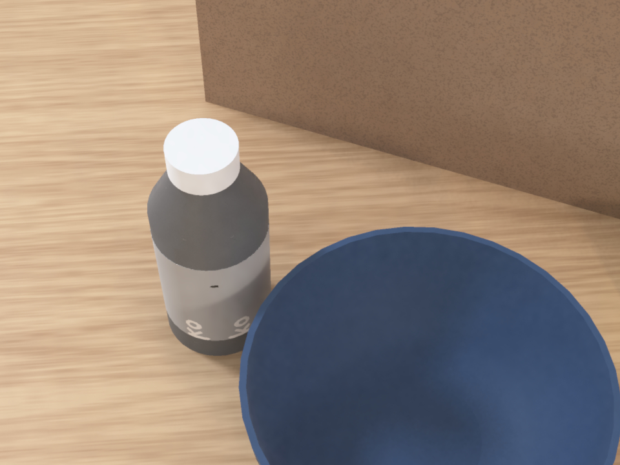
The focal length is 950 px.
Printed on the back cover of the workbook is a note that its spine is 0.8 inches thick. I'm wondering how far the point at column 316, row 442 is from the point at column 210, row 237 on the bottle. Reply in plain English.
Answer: The point at column 210, row 237 on the bottle and the point at column 316, row 442 are 4.3 inches apart.
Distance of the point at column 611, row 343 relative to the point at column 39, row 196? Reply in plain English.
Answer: Between the point at column 39, row 196 and the point at column 611, row 343, the distance is 12.2 inches.
